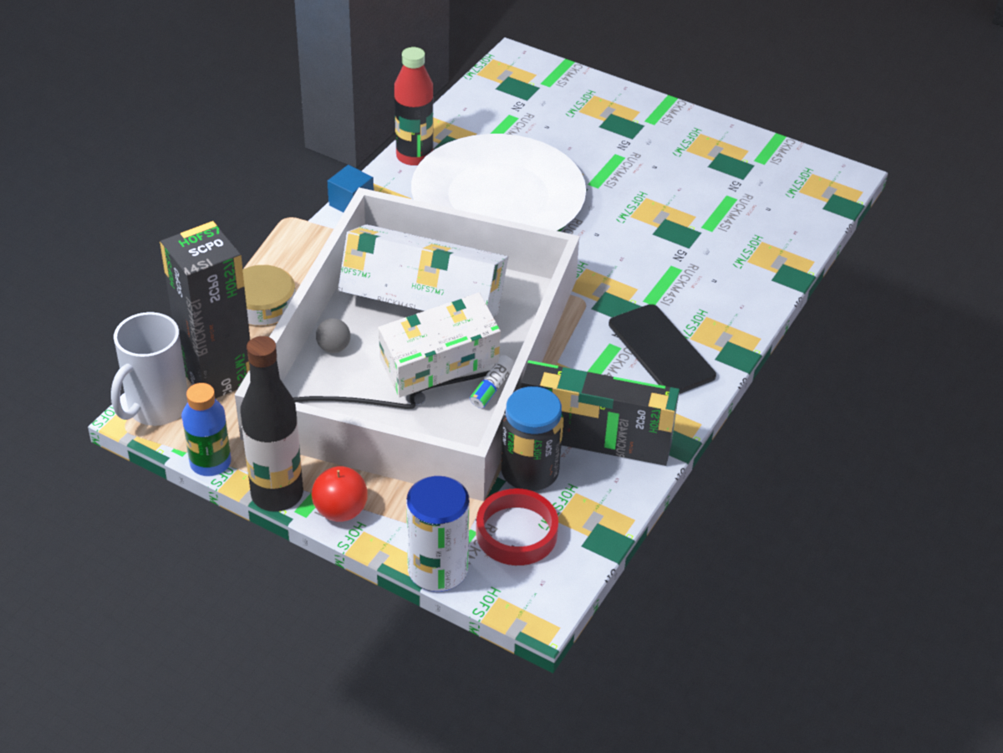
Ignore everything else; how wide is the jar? about 0.2 feet
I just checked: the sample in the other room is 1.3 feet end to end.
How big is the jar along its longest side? about 0.4 feet
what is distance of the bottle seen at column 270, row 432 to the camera about 5.7 feet
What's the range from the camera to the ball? about 6.5 feet
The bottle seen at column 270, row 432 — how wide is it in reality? about 0.2 feet
